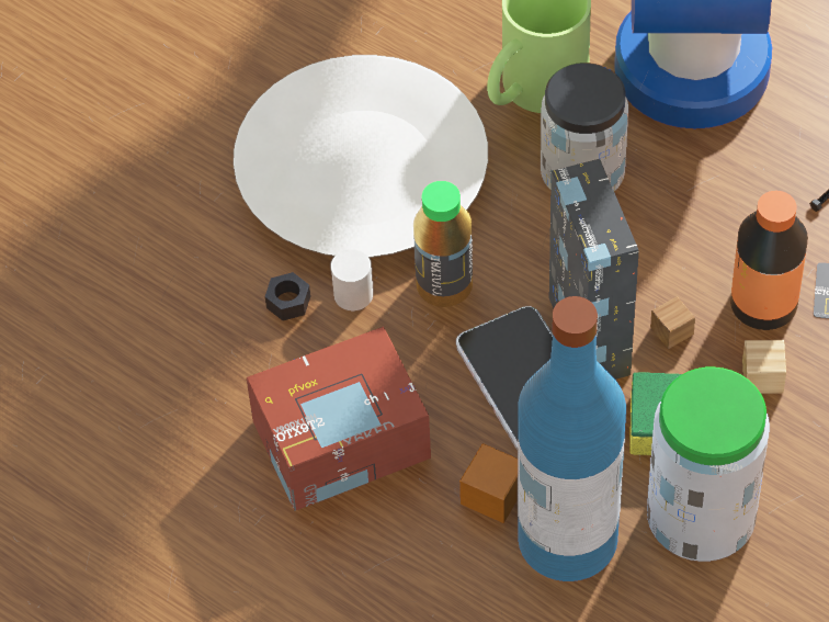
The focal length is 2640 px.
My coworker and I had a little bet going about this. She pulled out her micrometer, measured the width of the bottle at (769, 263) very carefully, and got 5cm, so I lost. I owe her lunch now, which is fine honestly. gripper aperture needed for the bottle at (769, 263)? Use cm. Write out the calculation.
True span ~ 5.0 cm (your figure)
There's nothing to calculate: the width is 5.0 cm.
